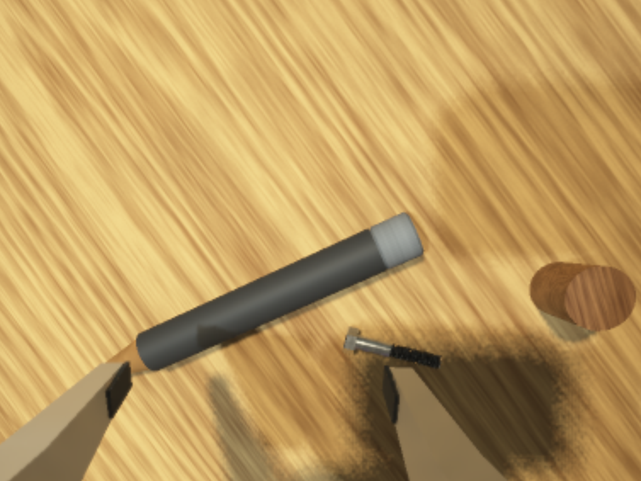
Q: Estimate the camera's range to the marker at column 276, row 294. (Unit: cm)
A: It's about 19 cm away.
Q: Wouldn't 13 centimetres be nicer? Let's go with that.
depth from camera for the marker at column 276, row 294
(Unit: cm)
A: 19 cm from the camera.
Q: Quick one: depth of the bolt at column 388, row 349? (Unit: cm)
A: Maybe 19.6 cm.
